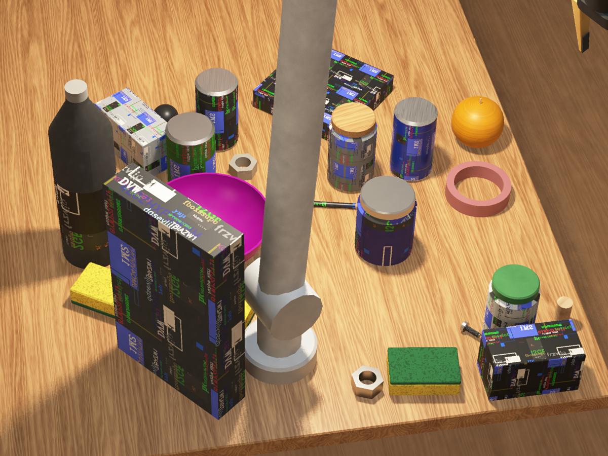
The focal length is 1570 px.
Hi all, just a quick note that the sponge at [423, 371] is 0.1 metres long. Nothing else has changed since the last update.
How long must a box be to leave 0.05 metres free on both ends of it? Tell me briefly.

Going by the figure you gave, it's 0.2 metres.

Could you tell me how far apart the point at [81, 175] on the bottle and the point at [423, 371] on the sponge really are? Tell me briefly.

0.55 metres

